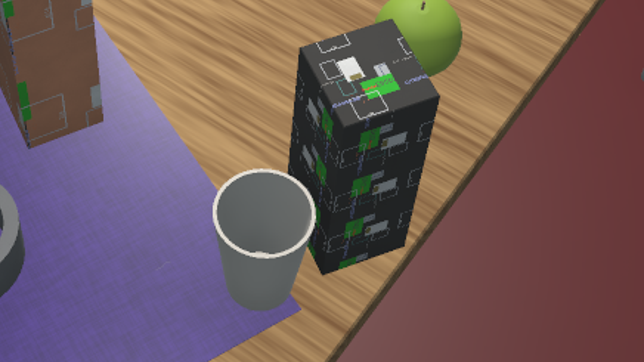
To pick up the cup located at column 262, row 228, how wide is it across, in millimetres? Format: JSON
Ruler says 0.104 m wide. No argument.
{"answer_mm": 104}

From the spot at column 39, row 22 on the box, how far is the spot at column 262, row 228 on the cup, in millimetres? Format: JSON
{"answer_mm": 335}

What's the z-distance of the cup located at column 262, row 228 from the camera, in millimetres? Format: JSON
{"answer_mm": 1509}

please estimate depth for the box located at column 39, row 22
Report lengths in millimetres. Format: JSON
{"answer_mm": 1470}

